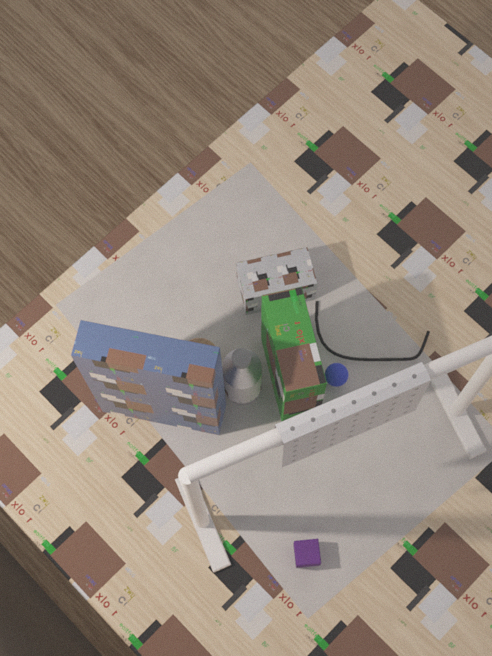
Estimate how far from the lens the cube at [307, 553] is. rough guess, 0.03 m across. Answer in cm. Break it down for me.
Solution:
Actual span ≈ 3.9 cm
Opposite edges: (295, 554), (319, 551)
Apparent span = sqrt((319 - 295)^2 + (554 - 551)^2) = 24 px
Focal length ≈ 1030 px
Distance = focal length * actual span / apparent span = 1030 * 3.9 / 24 = 167.4 cm
